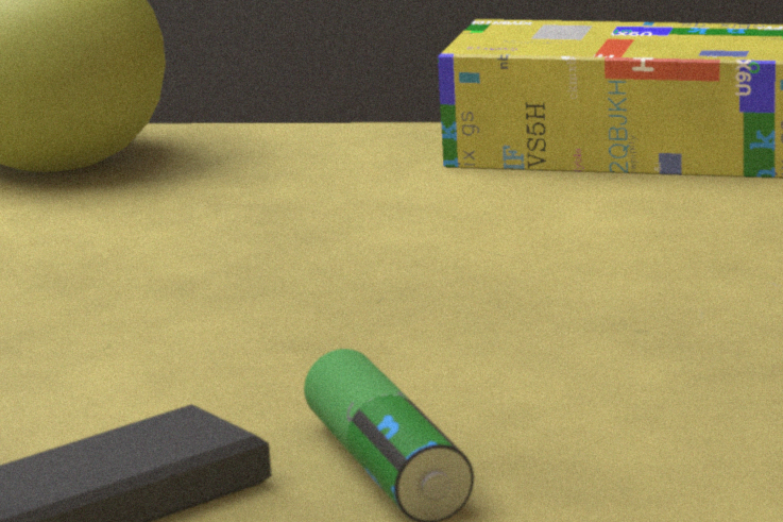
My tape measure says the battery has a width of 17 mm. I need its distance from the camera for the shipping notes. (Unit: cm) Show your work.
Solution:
Real span: about 1.7 cm (given)
Opposite edges: (359, 464), (417, 406)
Span in pixels = sqrt((417 - 359)^2 + (464 - 406)^2) = 82 px
Focal length: about 2450 px
Depth = focal length * real span / span in pixels = 2450 * 1.7 / 82 = 50.8 cm
